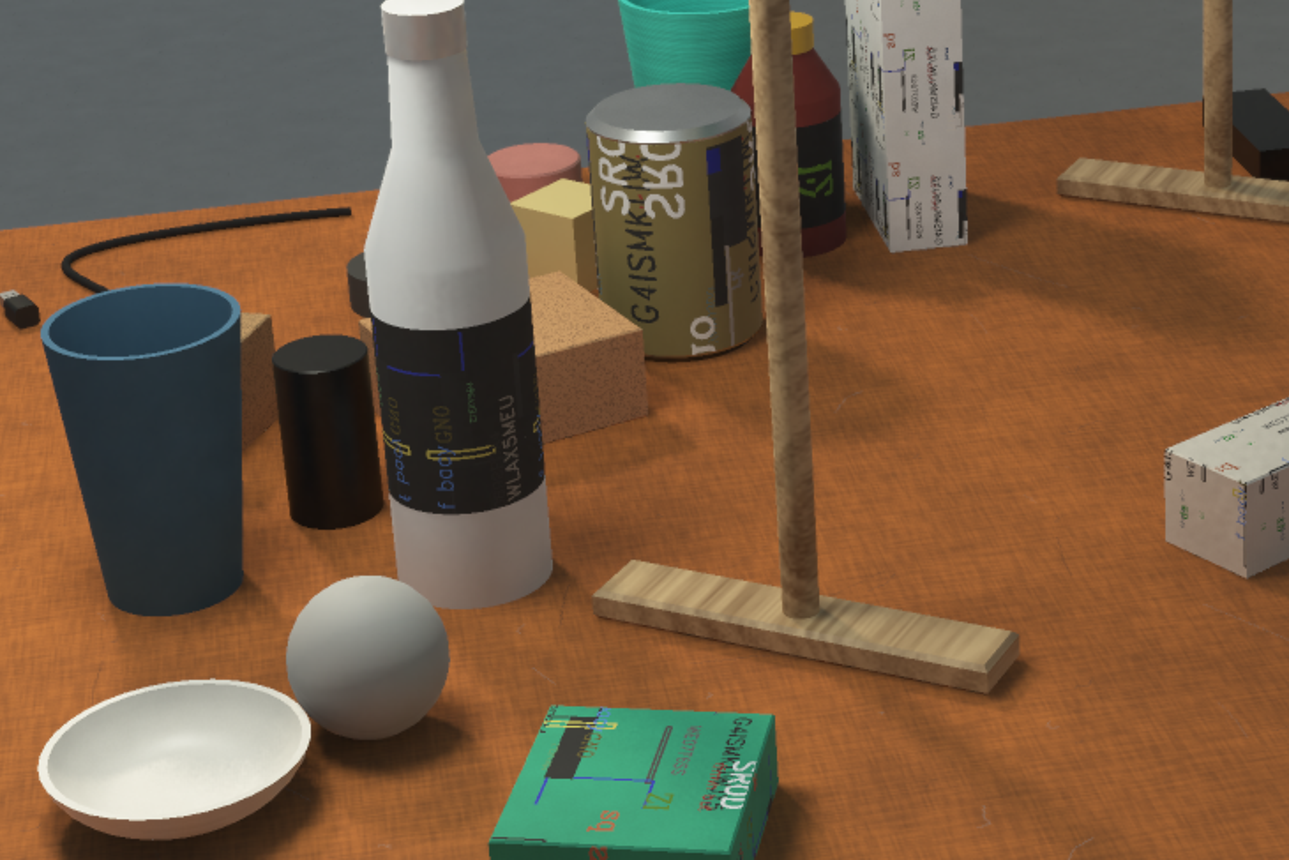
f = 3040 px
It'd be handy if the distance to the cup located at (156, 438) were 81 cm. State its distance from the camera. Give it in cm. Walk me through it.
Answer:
True span: about 6.2 cm
Edges: (71, 453), (240, 446)
Apparent span = sqrt((240 - 71)^2 + (453 - 446)^2) = 169 px
Depth = focal length * true span / apparent span = 3040 * 6.2 / 169 = 111.5 cm
